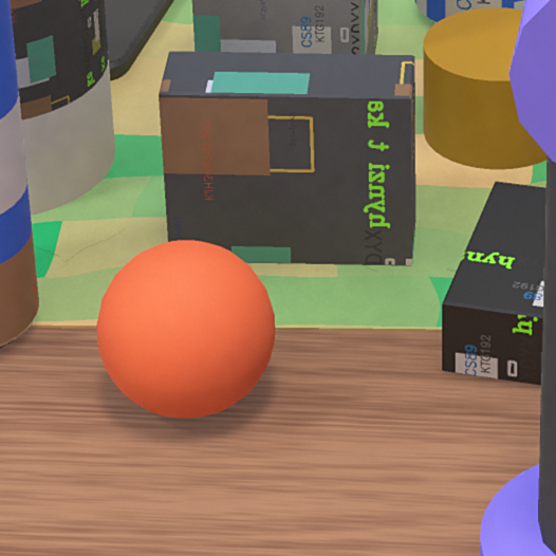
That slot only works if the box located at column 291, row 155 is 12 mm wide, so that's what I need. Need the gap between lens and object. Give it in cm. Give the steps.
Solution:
True span ≈ 8.6 cm
Edge pixels: (163, 156), (414, 160)
Span in the image = √((414 - 163)² + (160 - 156)²) = 251 px
Focal length ≈ 2630 px
Depth = focal length · true span / span in the image = 2630 · 8.6 / 251 = 90.1 cm
